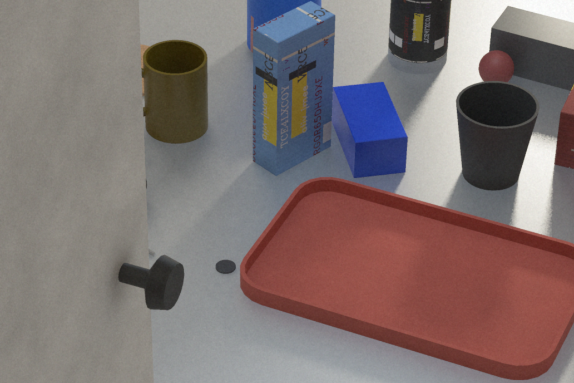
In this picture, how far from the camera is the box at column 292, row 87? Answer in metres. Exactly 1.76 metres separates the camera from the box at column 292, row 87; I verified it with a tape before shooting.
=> 1.76 metres.
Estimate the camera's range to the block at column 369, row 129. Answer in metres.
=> 1.8 metres.
